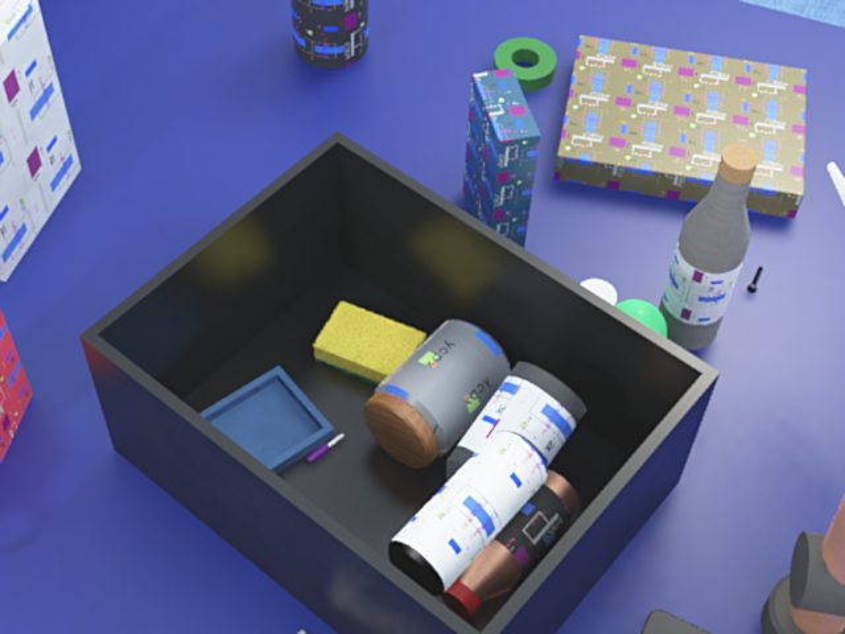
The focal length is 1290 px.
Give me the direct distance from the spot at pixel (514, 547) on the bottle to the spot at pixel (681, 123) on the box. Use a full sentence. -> Measured point to point, the spot at pixel (514, 547) on the bottle and the spot at pixel (681, 123) on the box are 54.2 centimetres apart.
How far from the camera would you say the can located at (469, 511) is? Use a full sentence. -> The can located at (469, 511) has a depth from the camera of 93.9 centimetres.
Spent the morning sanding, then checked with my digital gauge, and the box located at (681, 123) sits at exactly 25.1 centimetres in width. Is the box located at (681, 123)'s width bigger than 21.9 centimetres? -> Yes.
